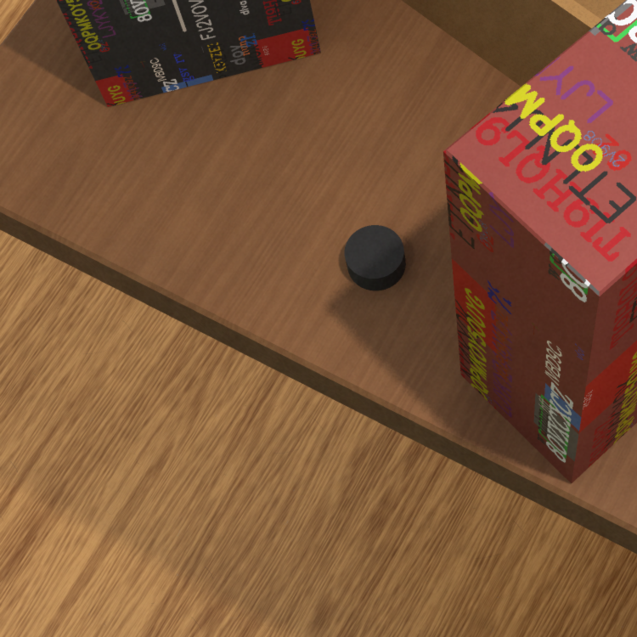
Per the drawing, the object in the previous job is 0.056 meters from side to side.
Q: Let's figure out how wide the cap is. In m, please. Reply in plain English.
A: I'd put it at 0.024 meters.
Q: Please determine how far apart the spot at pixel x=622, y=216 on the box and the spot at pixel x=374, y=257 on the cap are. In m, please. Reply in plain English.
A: 0.199 meters
